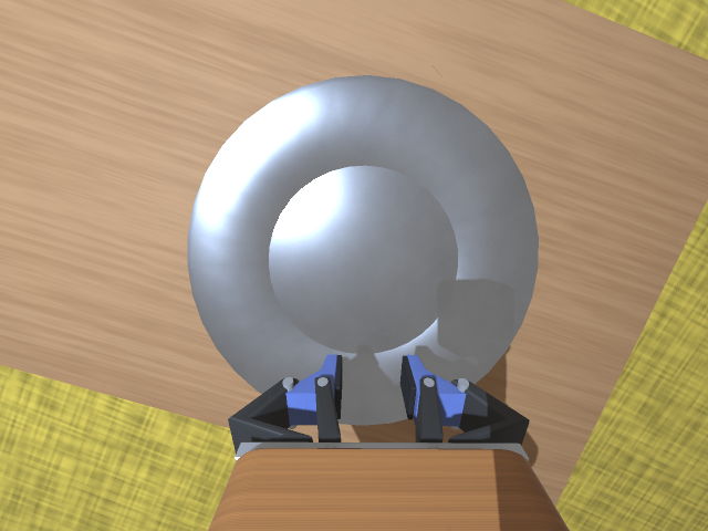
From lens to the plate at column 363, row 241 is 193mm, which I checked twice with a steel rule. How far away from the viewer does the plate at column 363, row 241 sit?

193mm

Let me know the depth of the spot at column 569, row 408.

220mm

